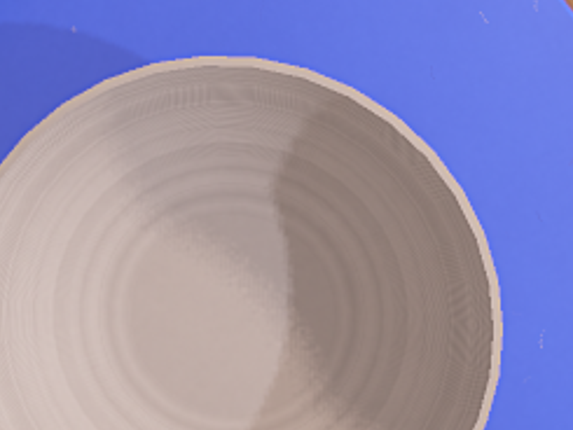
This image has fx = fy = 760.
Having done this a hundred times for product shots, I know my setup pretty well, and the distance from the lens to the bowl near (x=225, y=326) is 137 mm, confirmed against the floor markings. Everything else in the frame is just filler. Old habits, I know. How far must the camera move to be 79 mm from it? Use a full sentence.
Going by the figure you gave, it's 58 mm.

